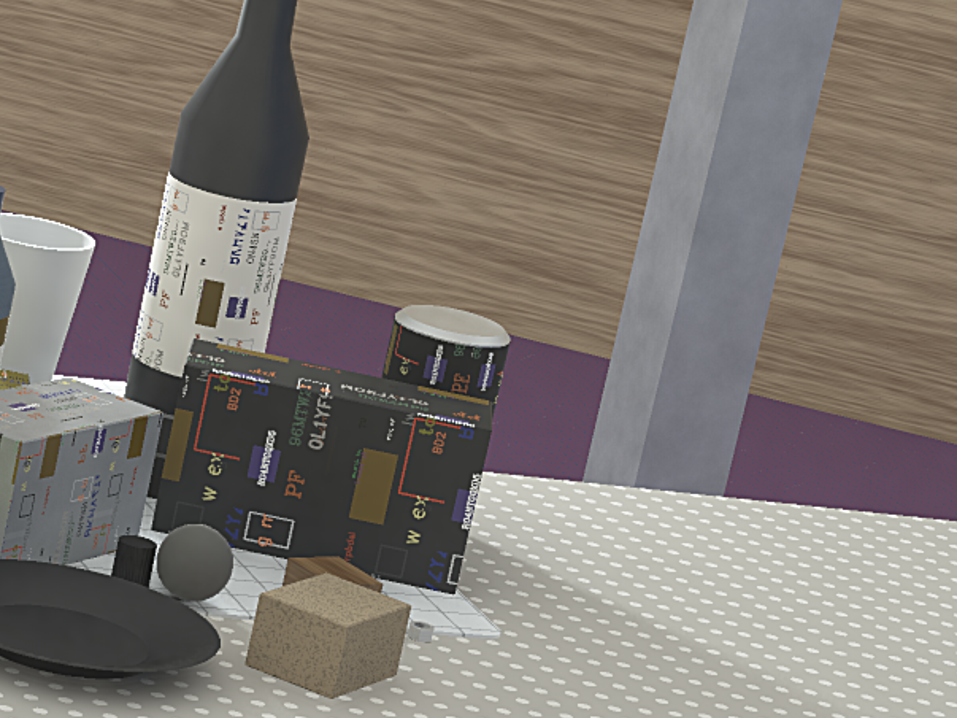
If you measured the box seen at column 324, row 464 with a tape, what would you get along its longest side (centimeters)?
17
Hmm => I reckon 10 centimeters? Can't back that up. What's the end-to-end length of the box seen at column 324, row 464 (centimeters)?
17
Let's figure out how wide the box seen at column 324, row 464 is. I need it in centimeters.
10
